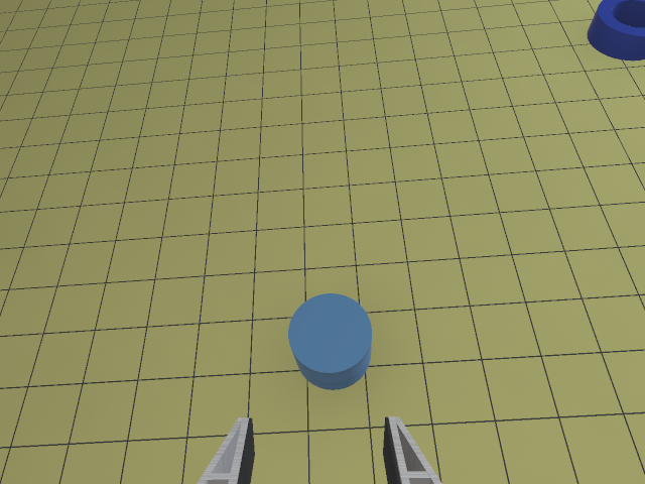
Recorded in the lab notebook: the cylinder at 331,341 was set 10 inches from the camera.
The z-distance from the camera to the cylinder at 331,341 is 10 inches.
